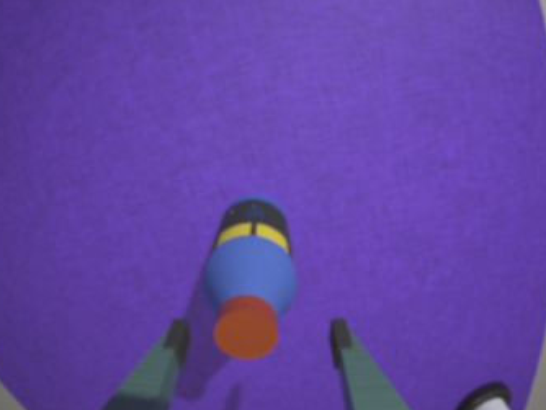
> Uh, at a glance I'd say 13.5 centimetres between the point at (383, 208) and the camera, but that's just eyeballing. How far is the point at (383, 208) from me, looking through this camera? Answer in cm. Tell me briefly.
That's 28.1 centimetres.
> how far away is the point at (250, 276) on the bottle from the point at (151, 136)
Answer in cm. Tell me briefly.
Roughly 15.4 centimetres in a straight line.
